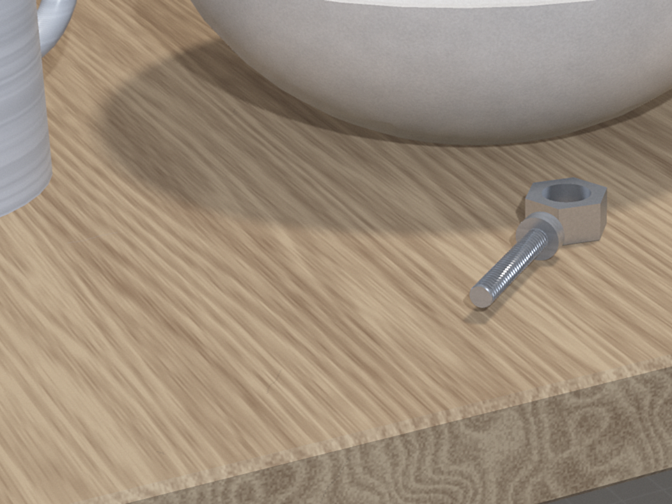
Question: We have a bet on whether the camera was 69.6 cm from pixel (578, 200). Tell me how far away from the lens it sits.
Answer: 56.5 cm

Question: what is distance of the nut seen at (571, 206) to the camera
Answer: 55 cm

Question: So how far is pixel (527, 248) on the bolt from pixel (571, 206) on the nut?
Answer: 2.3 cm

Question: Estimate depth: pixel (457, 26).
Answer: 55.6 cm

